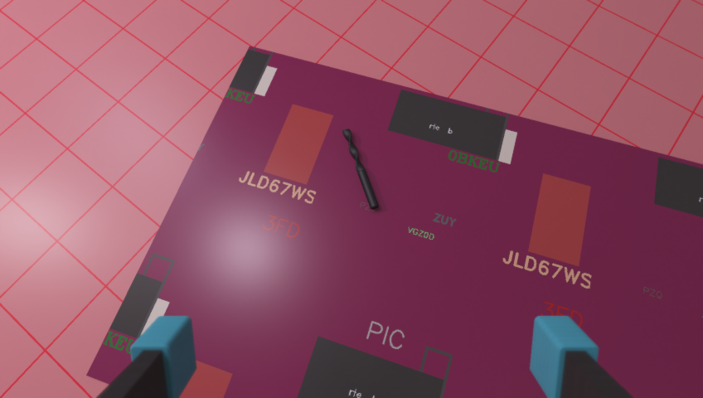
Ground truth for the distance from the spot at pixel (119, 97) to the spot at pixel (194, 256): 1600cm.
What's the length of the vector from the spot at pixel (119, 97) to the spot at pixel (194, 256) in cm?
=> 1600cm can't be right. It looks like about 15.6cm.
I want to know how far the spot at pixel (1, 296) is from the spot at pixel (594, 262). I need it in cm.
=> 41.5cm
